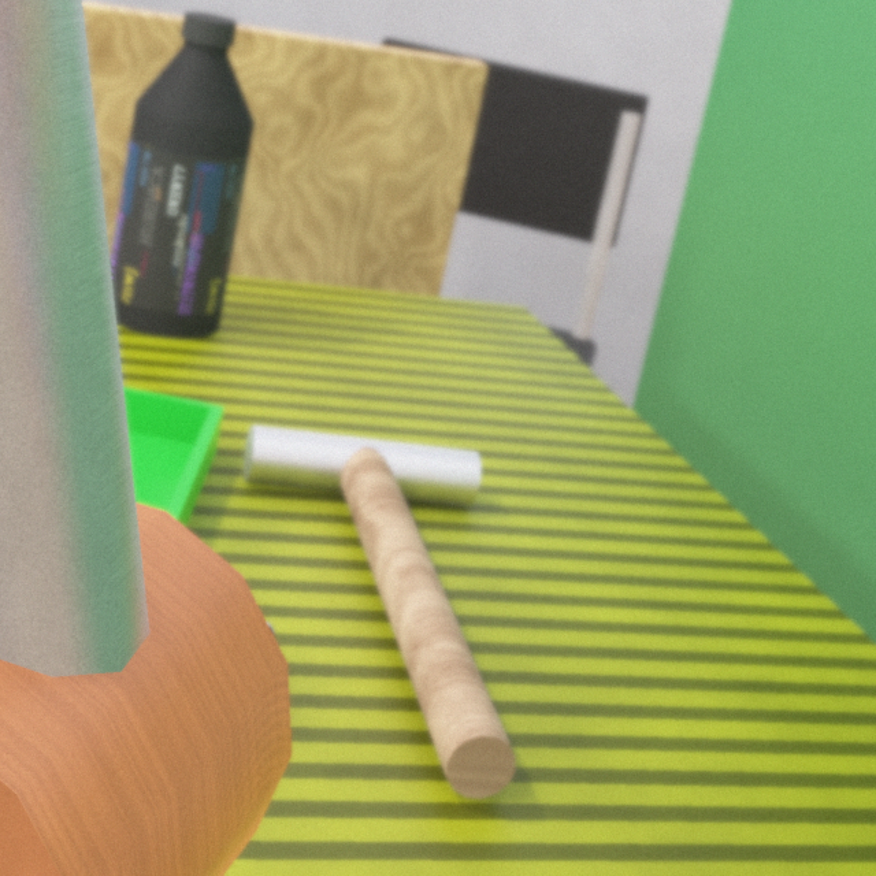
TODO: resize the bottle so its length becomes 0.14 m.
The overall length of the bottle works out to 0.18 m.
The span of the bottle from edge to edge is 0.07 m.
